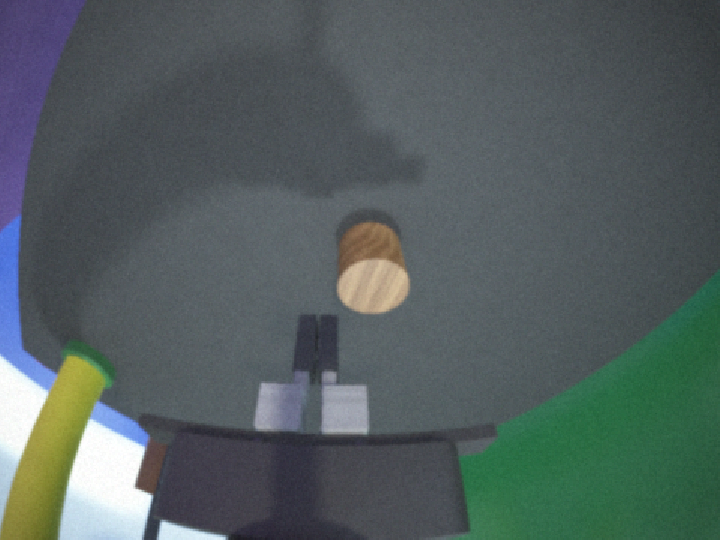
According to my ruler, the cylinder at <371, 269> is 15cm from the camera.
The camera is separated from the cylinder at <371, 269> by 15cm.
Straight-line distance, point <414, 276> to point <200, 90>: 16cm.
